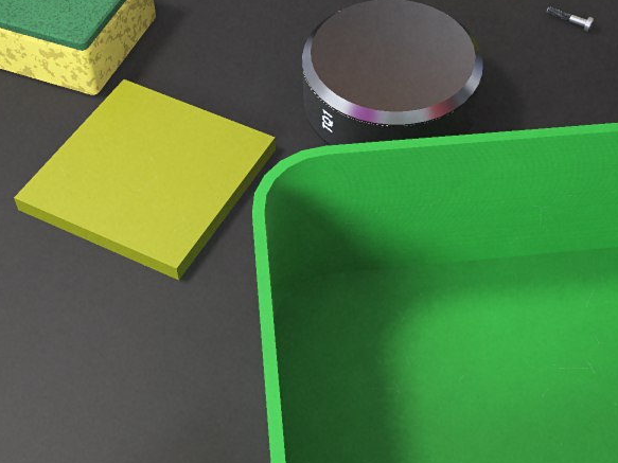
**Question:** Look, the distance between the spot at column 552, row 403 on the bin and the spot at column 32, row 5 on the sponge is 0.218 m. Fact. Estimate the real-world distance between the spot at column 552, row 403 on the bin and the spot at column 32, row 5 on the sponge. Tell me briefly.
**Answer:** The stated value is 0.218 m.

